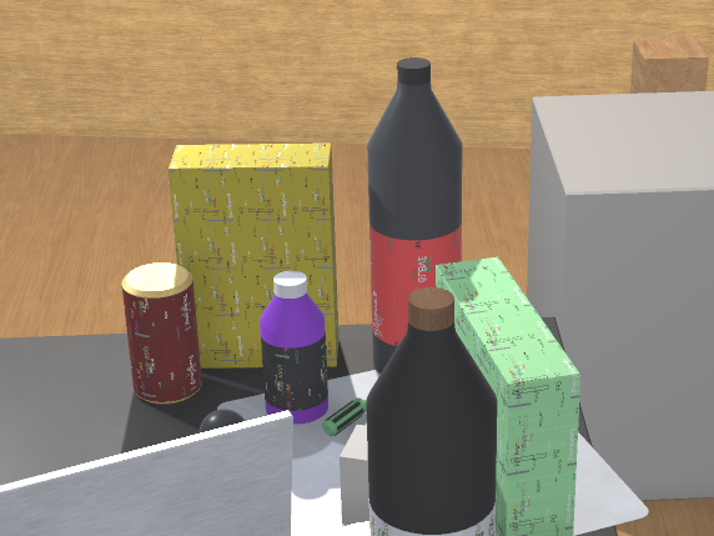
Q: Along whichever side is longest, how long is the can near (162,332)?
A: 0.13 m
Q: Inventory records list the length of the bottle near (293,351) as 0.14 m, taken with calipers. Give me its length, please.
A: 0.14 m
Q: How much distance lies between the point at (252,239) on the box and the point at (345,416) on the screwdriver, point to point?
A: 0.19 m
